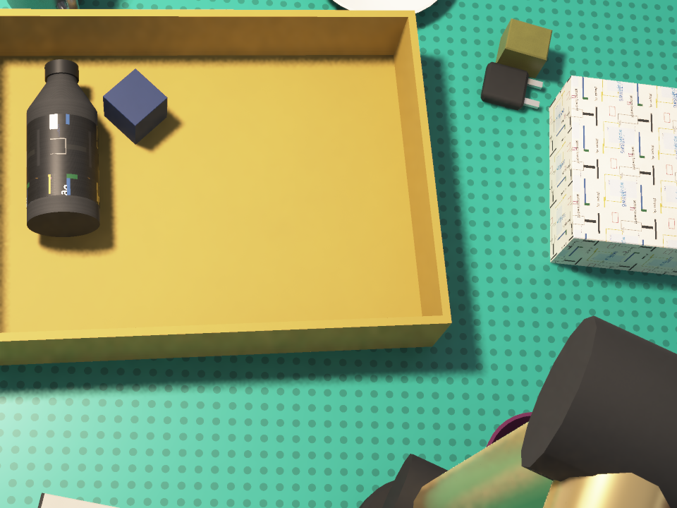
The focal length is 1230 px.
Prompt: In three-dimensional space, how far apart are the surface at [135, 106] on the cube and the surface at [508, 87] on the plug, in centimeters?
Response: Around 35.9 cm.

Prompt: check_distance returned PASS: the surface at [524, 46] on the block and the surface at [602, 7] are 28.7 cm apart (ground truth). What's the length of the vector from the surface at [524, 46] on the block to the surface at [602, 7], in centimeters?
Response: It's 28.7 cm, as stated.

